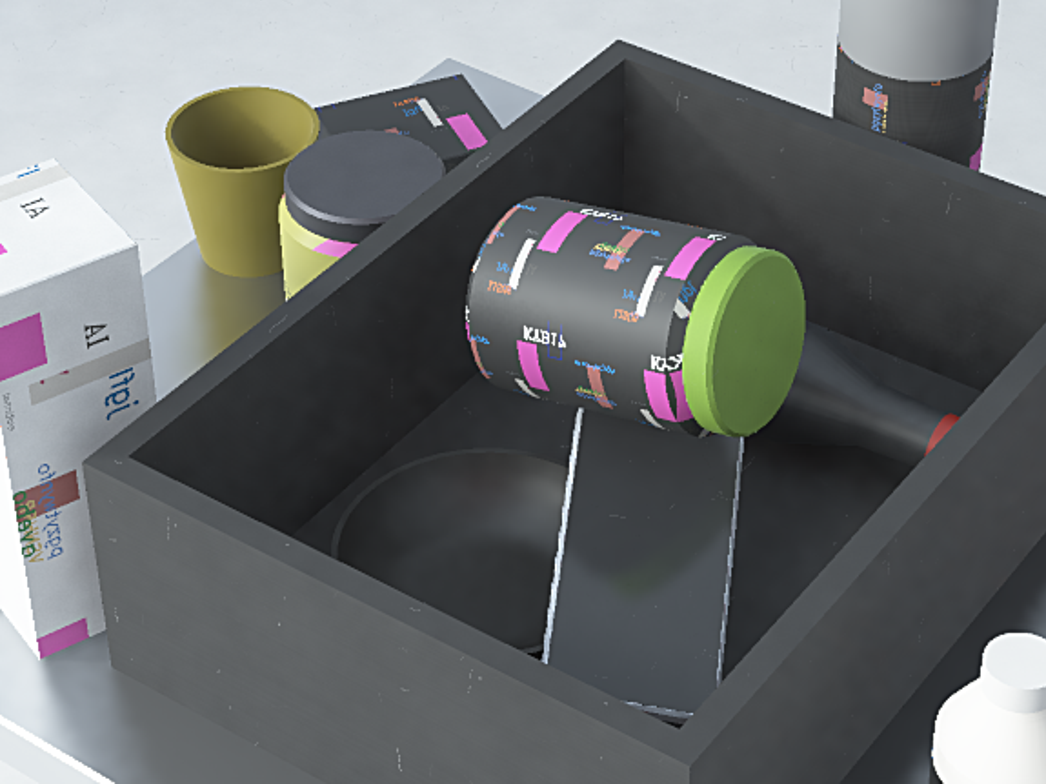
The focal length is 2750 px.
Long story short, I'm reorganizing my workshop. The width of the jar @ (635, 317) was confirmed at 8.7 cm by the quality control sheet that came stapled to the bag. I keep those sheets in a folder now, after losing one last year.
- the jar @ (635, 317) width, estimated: 8.7 cm
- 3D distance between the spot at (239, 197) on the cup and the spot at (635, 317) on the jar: 30.8 cm
